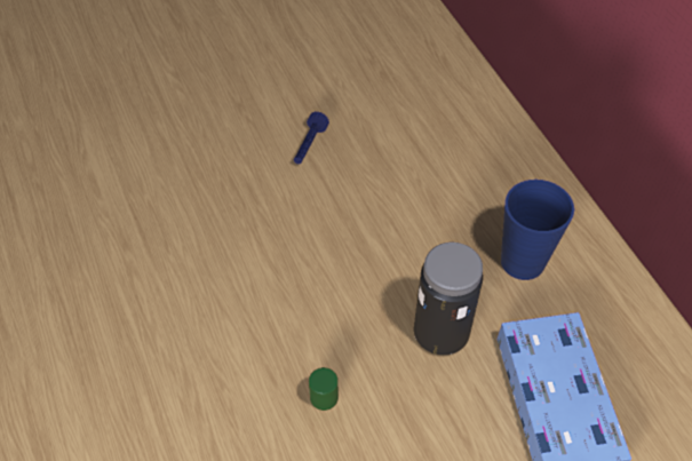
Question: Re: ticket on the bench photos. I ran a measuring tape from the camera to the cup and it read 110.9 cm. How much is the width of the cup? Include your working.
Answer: Distance from the camera ~ 110.9 cm, as given
Edges: (504, 227), (564, 232)
Size in pixels = sqrt((564 - 504)**2 + (232 - 227)**2) = 60 px
Focal length ~ 870 px
True size = distance from the camera * size in pixels / focal length = 110.9 * 60 / 870 = 7.6 cm
